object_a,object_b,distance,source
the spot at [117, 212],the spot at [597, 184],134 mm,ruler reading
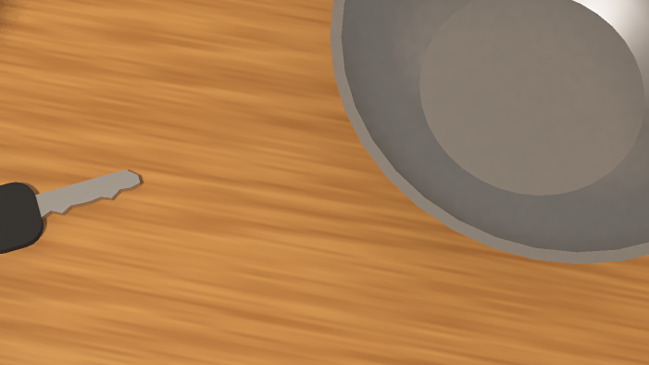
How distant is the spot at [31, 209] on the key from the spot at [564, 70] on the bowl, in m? 0.157 m.
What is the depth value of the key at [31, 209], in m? 0.297 m.
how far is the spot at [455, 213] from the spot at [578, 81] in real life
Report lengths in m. 0.066 m.
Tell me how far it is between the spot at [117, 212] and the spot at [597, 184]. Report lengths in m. 0.134 m.
